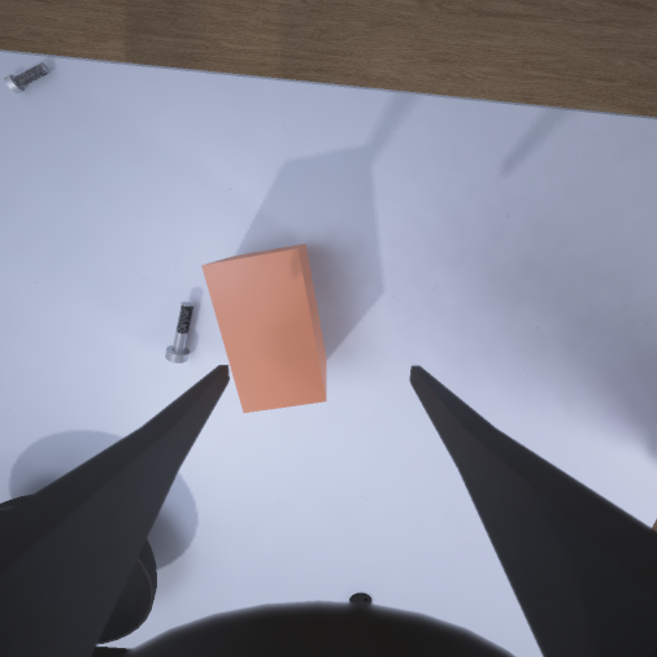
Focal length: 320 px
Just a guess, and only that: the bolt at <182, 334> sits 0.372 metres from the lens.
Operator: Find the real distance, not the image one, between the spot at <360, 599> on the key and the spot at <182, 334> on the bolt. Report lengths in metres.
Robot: ~0.375 metres
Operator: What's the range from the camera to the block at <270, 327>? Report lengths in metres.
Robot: 0.204 metres, roughly.
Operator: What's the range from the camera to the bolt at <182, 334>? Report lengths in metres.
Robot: 0.267 metres, roughly.
